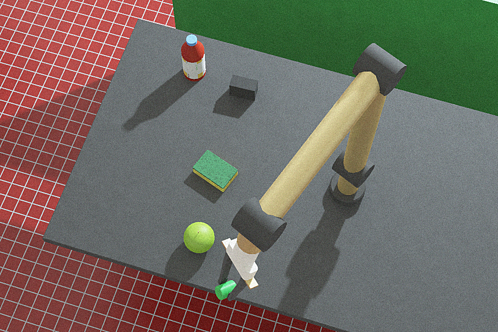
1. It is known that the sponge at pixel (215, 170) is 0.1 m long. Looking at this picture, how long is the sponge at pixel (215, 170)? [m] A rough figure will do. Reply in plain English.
0.1 m.
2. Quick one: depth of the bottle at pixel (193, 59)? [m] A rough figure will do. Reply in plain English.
2.1 m.
